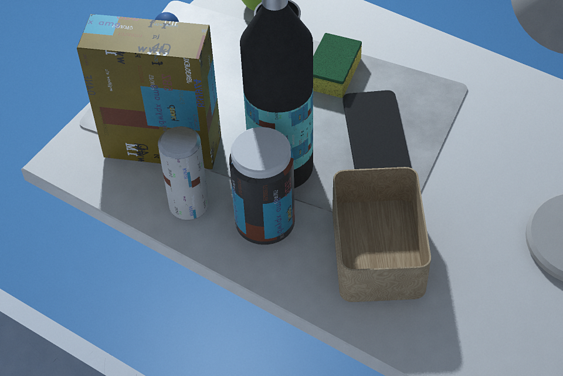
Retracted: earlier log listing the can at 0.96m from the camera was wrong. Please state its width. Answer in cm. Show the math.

Depth ≈ 129.5 cm
Opposite edges: (163, 176), (204, 169)
Apparent span = sqrt((204 - 163)^2 + (176 - 169)^2) = 42 px
Focal length ≈ 1020 px
Actual span = depth * apparent span / focal length = 129.5 * 42 / 1020 = 5.3 cm
